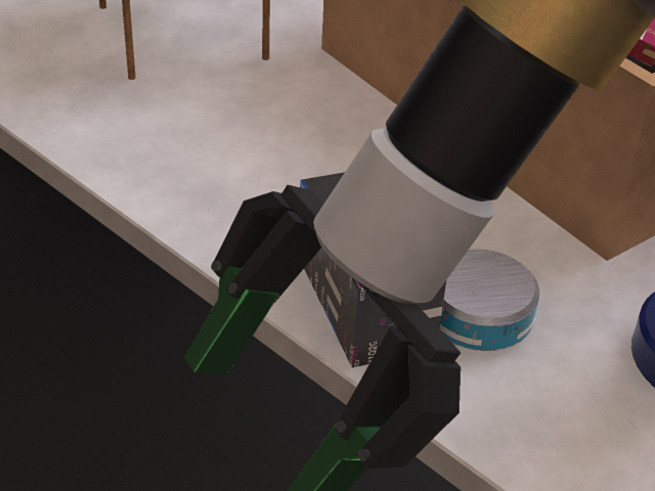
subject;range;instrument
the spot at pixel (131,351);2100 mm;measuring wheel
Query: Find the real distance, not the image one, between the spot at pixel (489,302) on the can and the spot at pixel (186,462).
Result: 1122 mm
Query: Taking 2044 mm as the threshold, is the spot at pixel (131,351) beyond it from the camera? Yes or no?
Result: yes
